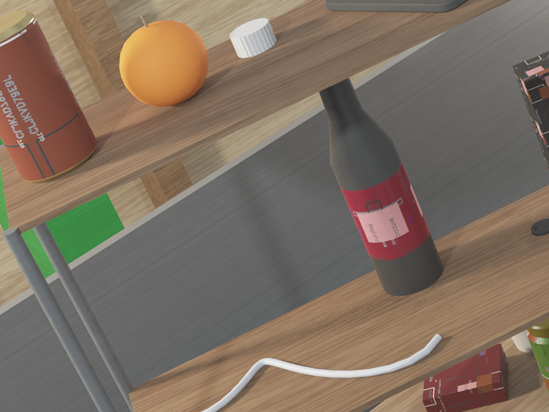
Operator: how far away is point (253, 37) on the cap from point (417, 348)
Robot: About 11.7 in, straight-line.
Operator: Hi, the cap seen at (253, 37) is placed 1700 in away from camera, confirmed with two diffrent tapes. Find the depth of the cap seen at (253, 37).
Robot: Roughly 45.8 in. The 1700 in figure must have the wrong number or unit.
